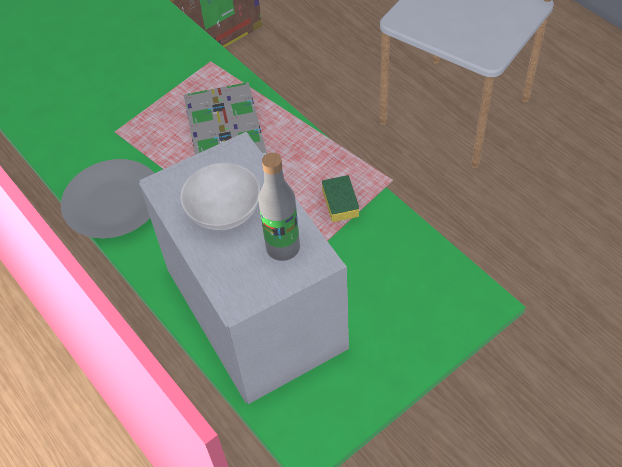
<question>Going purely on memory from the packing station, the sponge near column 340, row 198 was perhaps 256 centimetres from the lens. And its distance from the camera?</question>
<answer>188 centimetres</answer>
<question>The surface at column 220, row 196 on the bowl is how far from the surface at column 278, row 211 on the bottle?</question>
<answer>23 centimetres</answer>
